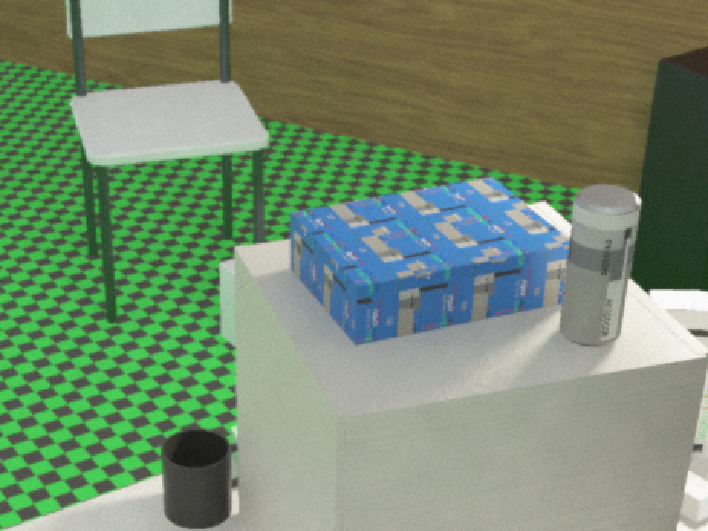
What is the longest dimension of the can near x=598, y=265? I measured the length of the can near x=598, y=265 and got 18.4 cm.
18.4 cm
